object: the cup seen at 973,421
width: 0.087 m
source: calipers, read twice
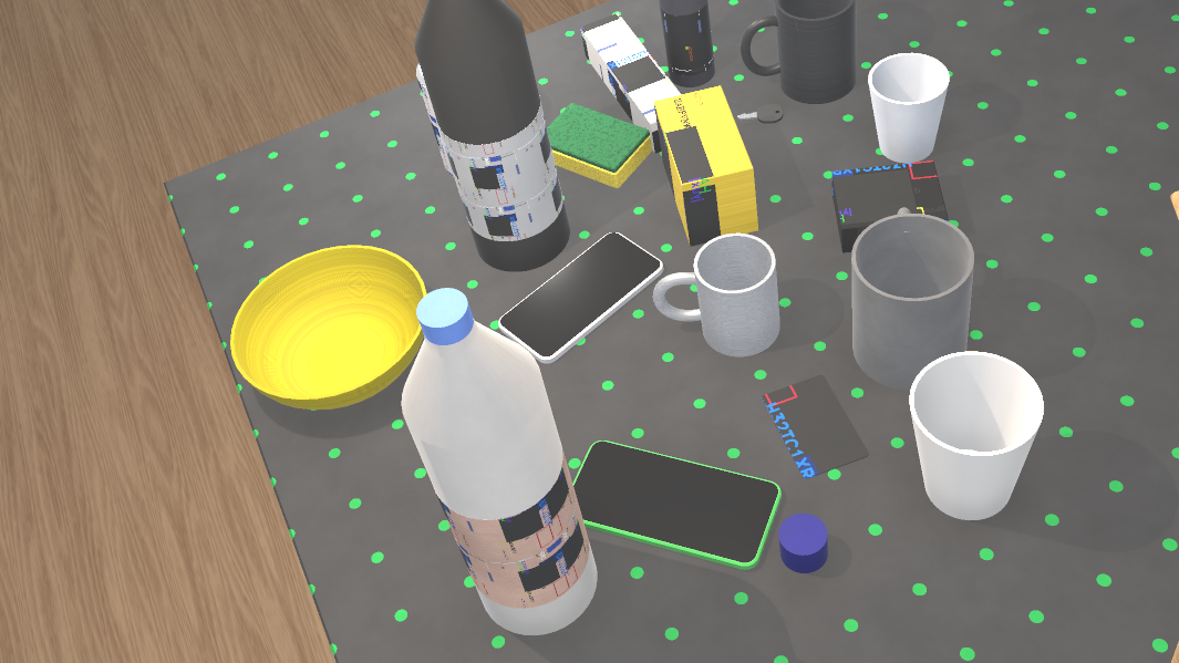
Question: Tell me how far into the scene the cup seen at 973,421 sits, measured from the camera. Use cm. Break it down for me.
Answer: Real size ≈ 8.7 cm (given)
Edges: (917, 445), (1040, 422)
Size in pixels = √((1040 − 917)² + (445 − 422)²) = 125 px
Focal length ≈ 1350 px
Depth = focal length × real size / size in pixels = 1350 × 8.7 / 125 = 94.0 cm
